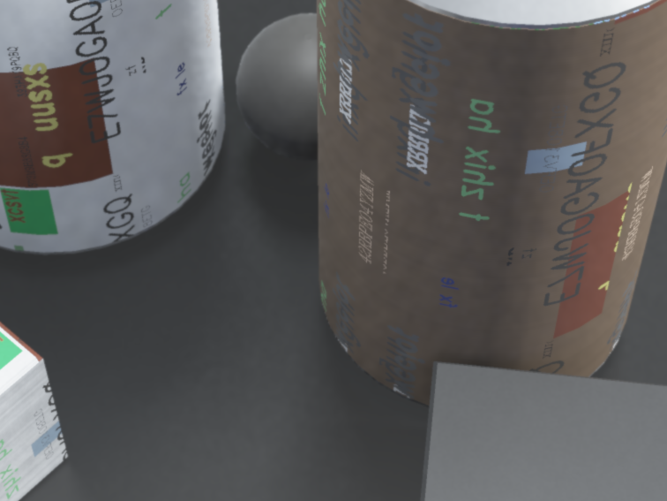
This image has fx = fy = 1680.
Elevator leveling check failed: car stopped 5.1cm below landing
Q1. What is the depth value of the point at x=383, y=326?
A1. 32.9cm.

